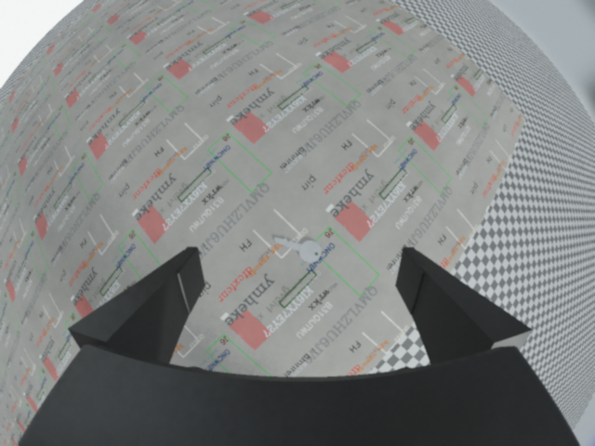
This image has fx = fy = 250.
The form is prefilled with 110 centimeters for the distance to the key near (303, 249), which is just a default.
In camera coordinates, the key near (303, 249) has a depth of 28.5 centimeters.
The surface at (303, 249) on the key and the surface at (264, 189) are 8.5 centimeters apart.
